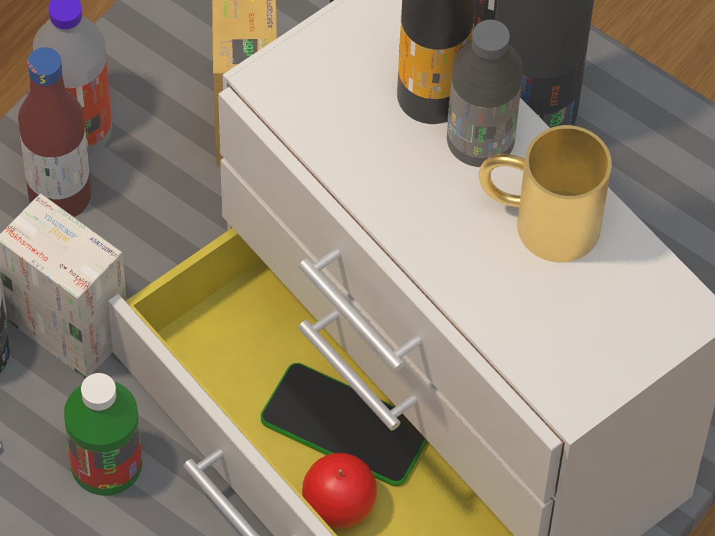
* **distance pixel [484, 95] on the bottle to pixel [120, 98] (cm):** 61
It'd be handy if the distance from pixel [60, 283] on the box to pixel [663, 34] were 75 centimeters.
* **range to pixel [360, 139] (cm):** 278
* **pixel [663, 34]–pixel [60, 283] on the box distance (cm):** 132
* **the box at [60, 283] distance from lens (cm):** 291
